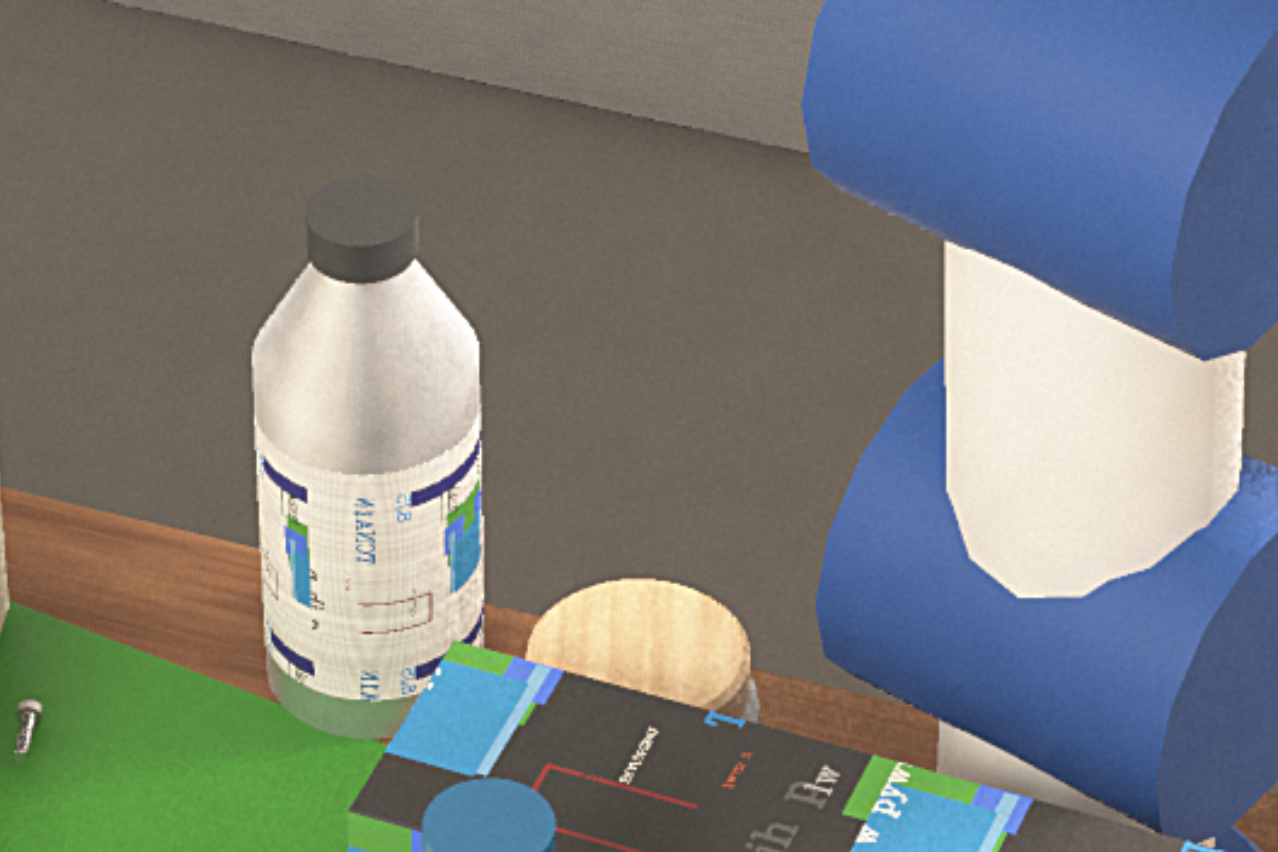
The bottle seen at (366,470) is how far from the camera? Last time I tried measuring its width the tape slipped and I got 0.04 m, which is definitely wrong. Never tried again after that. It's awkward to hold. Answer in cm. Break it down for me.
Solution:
Physical span ≈ 6.1 cm
Opposite edges: (258, 462), (481, 452)
Span in the image = √((481 - 258)² + (462 - 452)²) = 223 px
Focal length ≈ 6230 px
Depth = focal length × physical span / span in the image = 6230 × 6.1 / 223 = 170.4 cm
